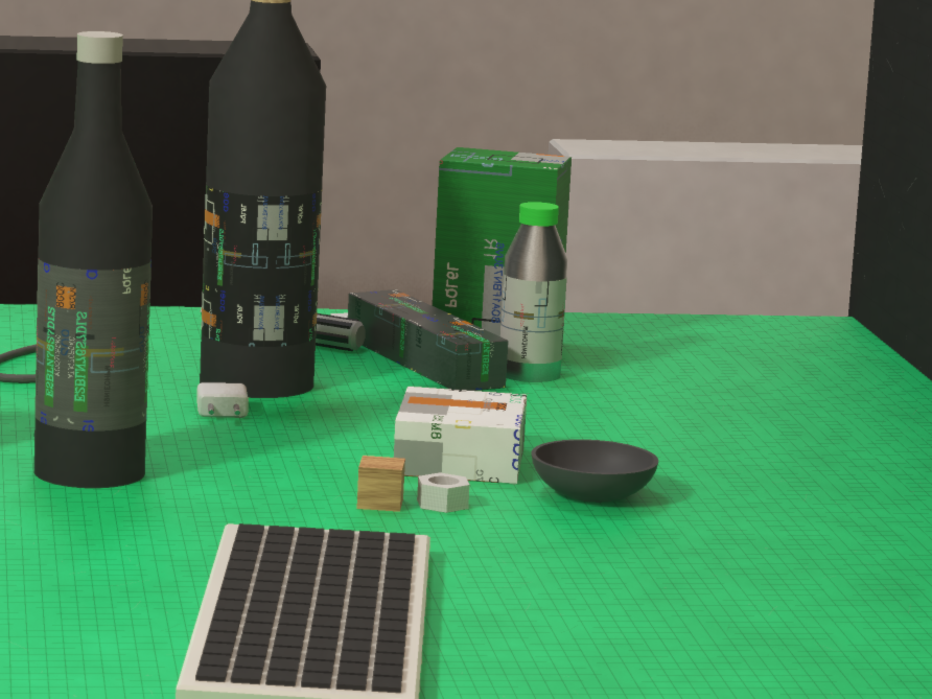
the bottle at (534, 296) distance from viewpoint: 233 cm
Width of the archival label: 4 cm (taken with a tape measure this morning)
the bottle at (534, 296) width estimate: 5 cm
